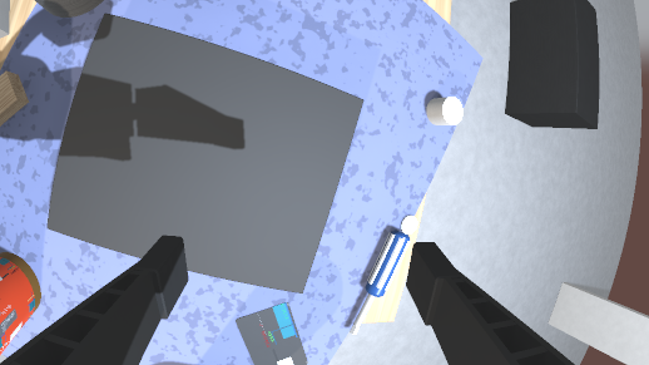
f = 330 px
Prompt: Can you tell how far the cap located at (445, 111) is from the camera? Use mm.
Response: 302 mm

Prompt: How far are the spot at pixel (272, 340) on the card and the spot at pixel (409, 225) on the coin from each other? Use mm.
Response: 181 mm

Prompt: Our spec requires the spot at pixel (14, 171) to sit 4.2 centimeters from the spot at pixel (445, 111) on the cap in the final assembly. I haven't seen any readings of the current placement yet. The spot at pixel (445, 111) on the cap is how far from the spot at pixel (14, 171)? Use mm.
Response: 403 mm

